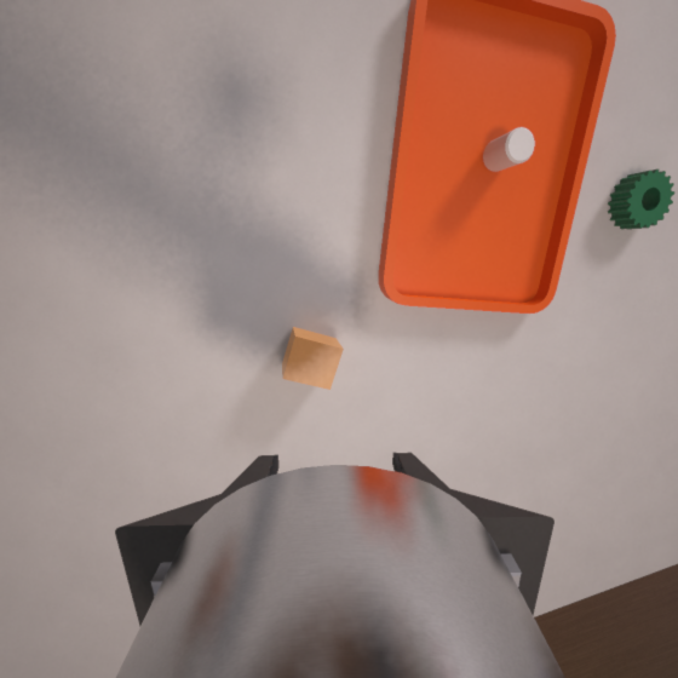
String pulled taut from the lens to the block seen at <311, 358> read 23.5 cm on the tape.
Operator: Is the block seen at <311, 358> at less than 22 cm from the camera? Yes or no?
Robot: No.
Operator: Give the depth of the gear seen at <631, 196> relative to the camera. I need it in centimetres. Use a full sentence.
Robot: The range from the camera to the gear seen at <631, 196> is 26.4 cm.
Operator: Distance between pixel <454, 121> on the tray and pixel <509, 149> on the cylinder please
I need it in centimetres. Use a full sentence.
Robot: A string stretched from pixel <454, 121> on the tray to pixel <509, 149> on the cylinder would measure 4.5 cm.
